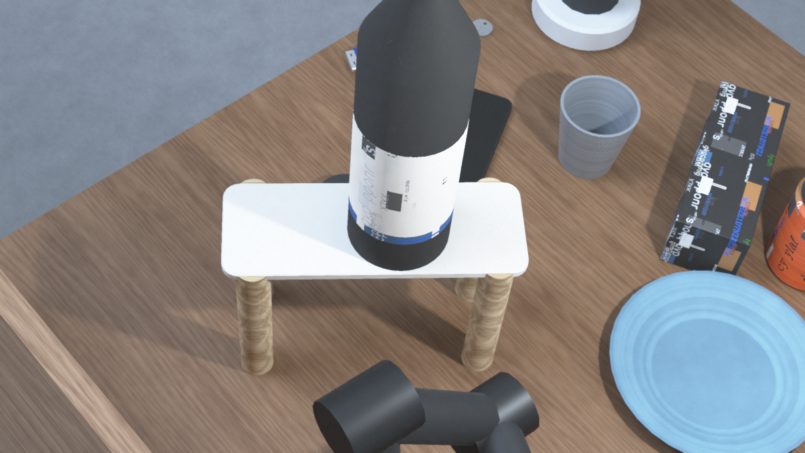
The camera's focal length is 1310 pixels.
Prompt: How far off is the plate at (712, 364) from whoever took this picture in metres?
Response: 1.25 m

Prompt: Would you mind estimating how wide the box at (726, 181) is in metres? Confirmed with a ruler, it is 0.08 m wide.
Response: 0.08 m

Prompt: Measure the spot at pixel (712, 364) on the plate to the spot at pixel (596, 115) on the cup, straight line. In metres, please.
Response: 0.31 m

